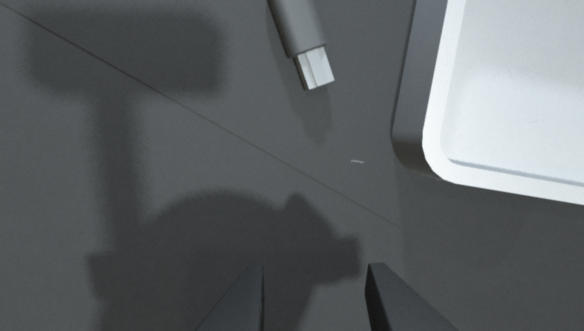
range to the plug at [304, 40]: 0.181 m
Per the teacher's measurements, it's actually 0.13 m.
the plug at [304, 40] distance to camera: 0.13 m
